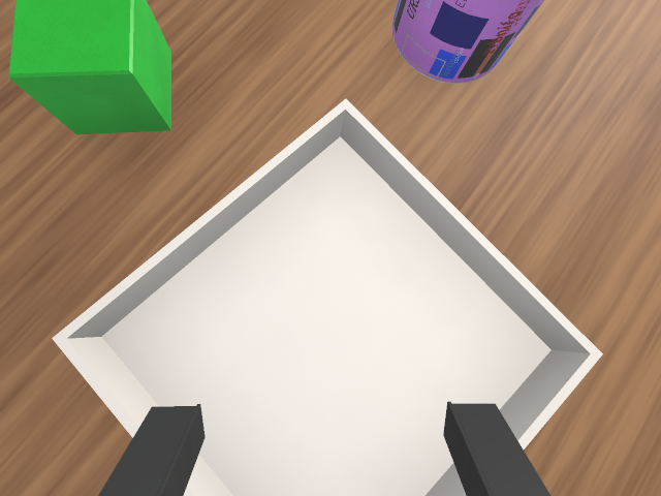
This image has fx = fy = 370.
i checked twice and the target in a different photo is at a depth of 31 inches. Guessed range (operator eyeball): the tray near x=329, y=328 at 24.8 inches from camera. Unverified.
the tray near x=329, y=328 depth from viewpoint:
7 inches.
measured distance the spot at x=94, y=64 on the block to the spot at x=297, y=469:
7.4 inches.
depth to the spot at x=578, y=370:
6.2 inches.
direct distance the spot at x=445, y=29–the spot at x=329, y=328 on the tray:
5.9 inches.
